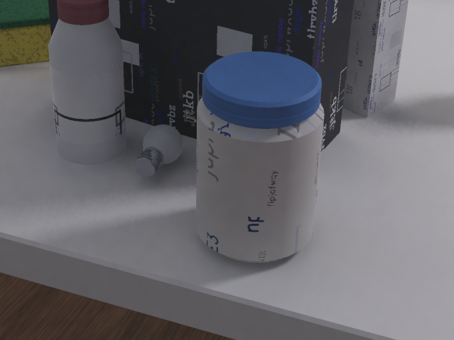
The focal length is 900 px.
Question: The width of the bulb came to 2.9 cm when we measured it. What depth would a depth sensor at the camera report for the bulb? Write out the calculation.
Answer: Physical span ~ 2.9 cm (as stated)
Endpoints: (145, 134), (165, 163)
Apparent span = sqrt((165 - 145)**2 + (163 - 134)**2) = 35 px
Distance from the camera = focal length * physical span / apparent span = 900 * 2.9 / 35 = 74.6 cm
